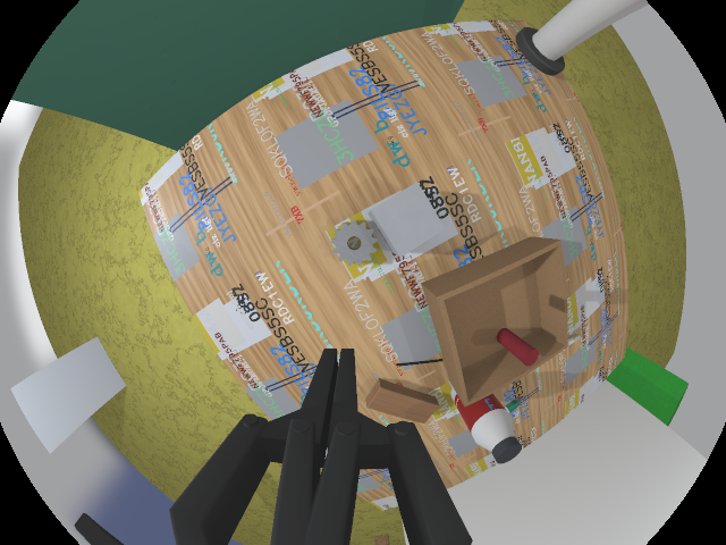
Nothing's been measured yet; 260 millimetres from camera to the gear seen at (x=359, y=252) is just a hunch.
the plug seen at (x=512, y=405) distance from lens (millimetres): 289
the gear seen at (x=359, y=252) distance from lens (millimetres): 229
